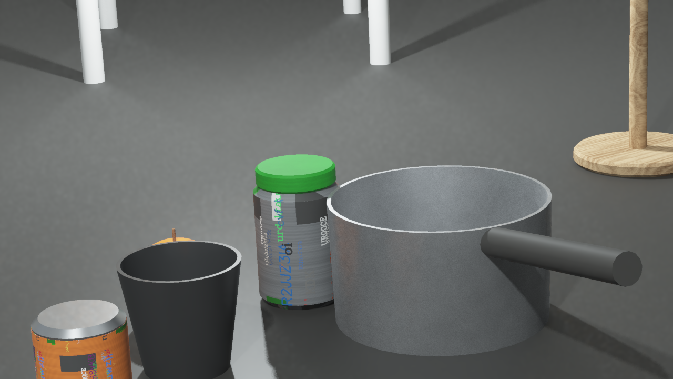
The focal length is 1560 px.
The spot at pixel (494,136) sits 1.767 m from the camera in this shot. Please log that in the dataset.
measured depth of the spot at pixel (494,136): 1.767 m
